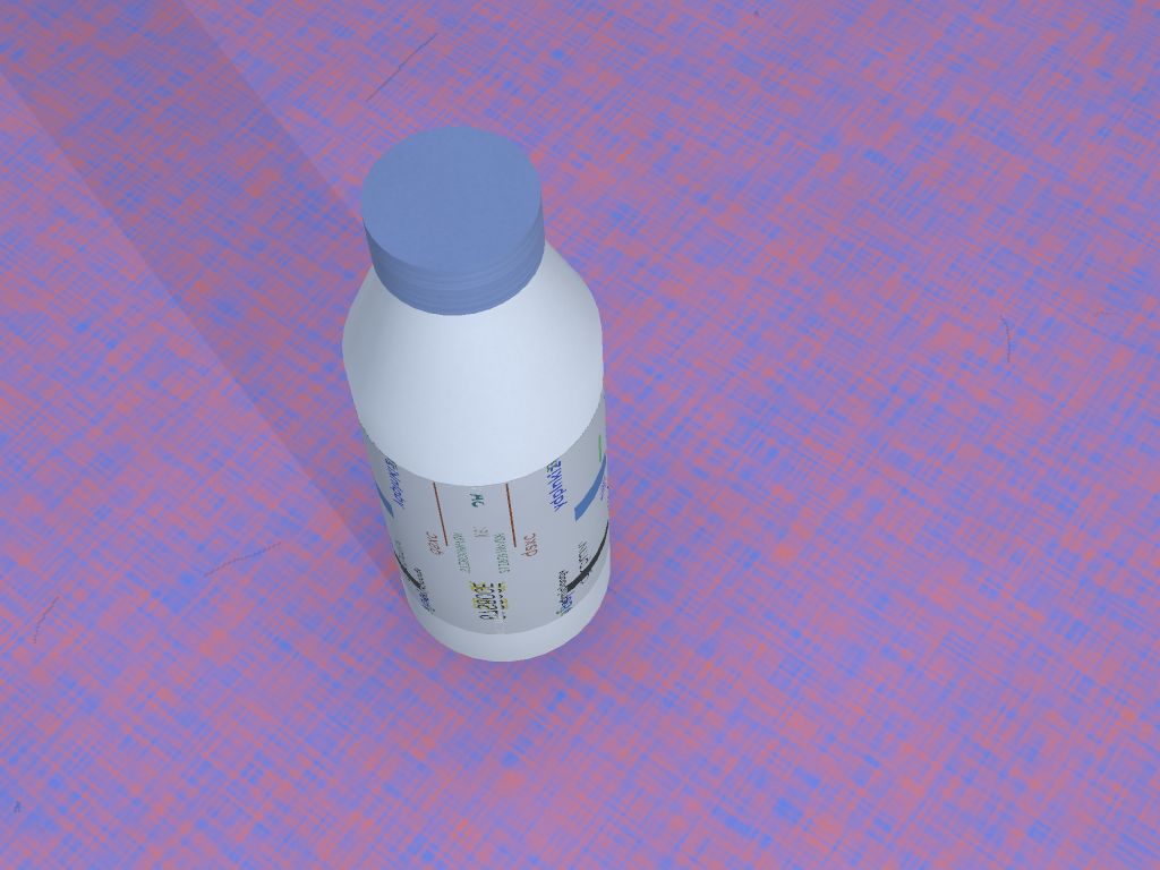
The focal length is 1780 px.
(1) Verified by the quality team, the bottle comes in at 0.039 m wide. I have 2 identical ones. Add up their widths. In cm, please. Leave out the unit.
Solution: 7.8
